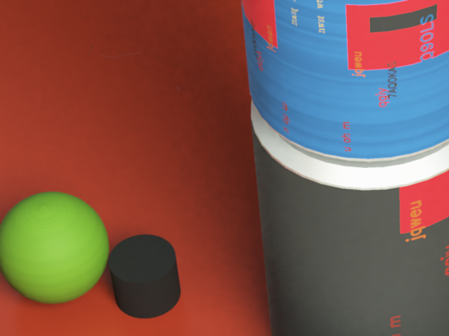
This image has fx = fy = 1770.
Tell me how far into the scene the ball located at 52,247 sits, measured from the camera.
The camera is 0.605 m from the ball located at 52,247.
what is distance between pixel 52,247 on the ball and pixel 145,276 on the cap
It's about 0.034 m.
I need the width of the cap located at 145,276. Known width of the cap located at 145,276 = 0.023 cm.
I think there's been a mix-up: it looks like 0.023 m, not 0.023 cm.
